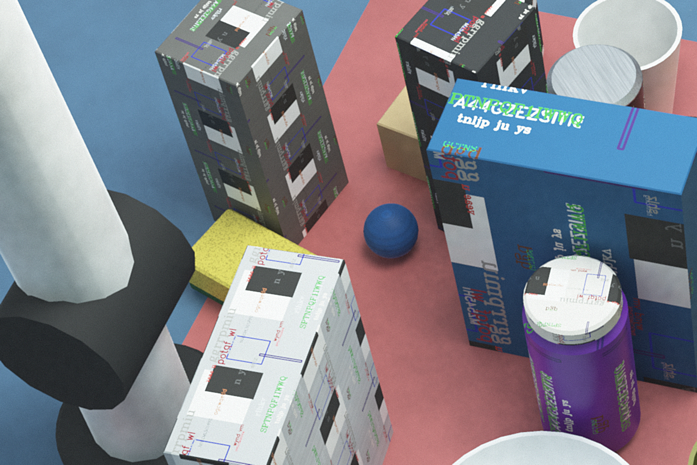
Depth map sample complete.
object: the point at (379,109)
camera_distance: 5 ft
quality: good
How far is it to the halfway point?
2.5 ft
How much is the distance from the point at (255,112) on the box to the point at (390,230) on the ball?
about 0.4 ft
